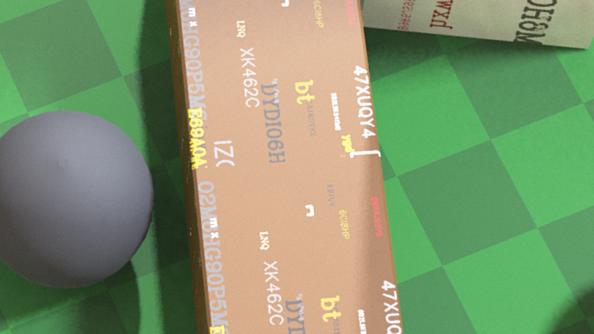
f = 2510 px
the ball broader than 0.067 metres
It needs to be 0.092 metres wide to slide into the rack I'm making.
Nope.

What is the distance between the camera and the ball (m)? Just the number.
0.582

